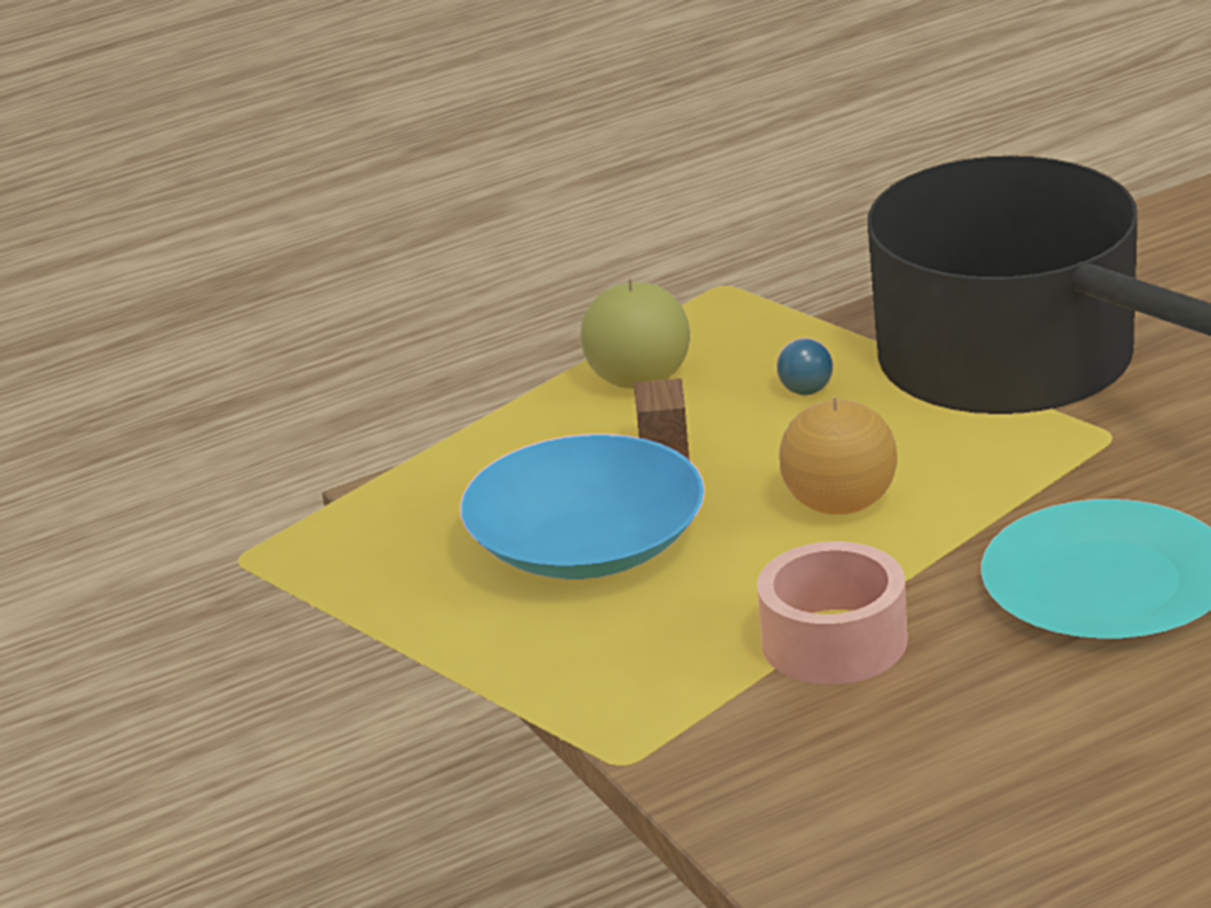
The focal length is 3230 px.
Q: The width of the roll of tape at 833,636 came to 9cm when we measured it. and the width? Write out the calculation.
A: Actual span ≈ 9.0 cm (your figure)
So the width is 9.0 cm.
